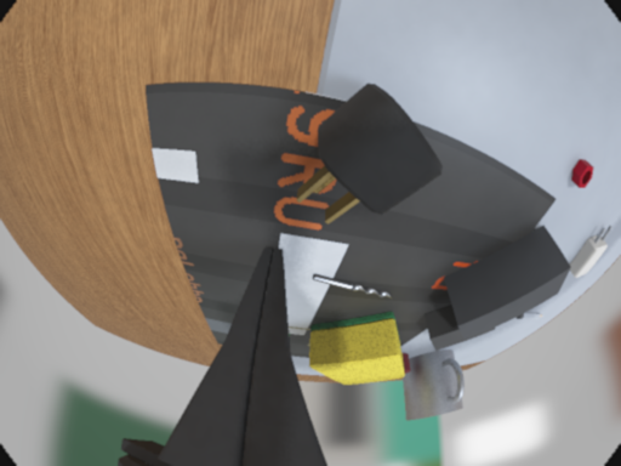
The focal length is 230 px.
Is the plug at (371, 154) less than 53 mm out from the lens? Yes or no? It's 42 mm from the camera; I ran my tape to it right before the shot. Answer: yes
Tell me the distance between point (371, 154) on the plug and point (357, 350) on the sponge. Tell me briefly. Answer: 128 mm
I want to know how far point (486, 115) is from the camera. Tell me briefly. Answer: Depth: 55 mm.
